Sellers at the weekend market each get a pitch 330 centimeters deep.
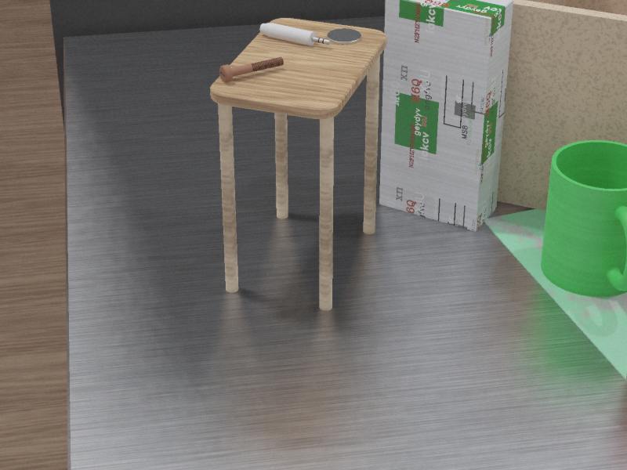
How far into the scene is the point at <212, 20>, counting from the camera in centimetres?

The distance between the lens and the point at <212, 20> is 140 centimeters.

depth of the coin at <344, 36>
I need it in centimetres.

The z-distance from the camera to the coin at <344, 36> is 96 centimeters.

